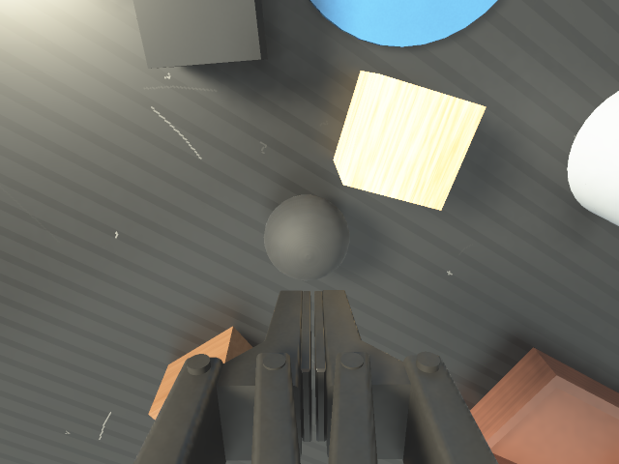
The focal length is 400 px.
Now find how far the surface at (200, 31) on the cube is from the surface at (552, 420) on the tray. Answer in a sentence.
Measured in 3D, the distance from the surface at (552, 420) on the tray to the surface at (200, 31) on the cube is 29.4 cm.
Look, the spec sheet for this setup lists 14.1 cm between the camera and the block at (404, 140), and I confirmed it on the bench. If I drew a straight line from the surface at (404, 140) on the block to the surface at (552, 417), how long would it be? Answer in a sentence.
The segment joining the surface at (404, 140) on the block and the surface at (552, 417) has a length of 22.3 cm.
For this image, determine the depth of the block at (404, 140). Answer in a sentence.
The block at (404, 140) sits 14.1 cm from the camera.
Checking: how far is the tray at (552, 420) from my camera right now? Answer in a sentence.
The distance from the camera to the tray at (552, 420) is 25.3 cm.
